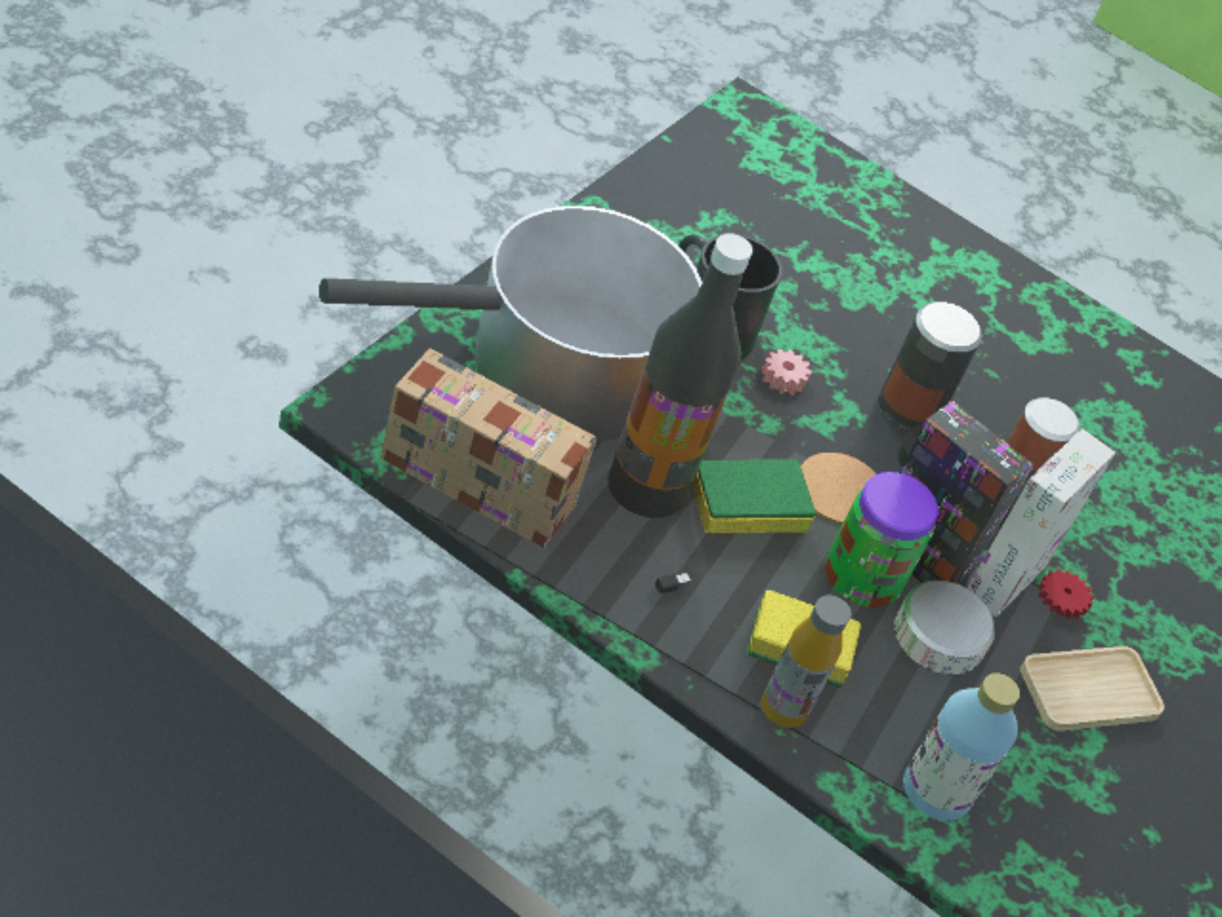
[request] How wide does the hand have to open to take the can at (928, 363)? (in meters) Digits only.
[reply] 0.06
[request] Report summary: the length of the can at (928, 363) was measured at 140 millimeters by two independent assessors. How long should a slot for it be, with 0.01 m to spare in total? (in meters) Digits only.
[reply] 0.15
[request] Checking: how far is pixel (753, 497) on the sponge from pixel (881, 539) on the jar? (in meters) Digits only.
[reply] 0.15
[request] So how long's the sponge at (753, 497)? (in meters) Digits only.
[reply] 0.11
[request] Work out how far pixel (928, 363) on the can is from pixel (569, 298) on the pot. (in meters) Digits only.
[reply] 0.38
